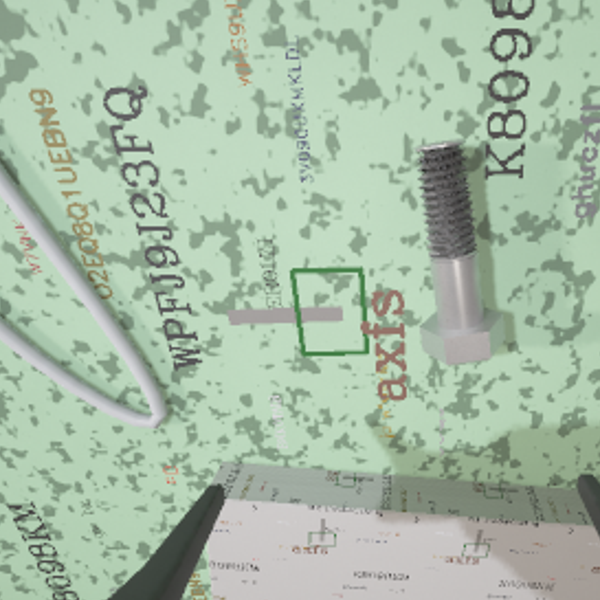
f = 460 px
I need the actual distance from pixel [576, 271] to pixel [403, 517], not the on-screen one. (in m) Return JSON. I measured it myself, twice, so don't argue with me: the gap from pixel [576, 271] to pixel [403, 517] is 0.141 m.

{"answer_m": 0.141}

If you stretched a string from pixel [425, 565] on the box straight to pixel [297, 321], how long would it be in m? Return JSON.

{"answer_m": 0.141}

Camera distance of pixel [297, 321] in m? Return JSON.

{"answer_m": 0.215}

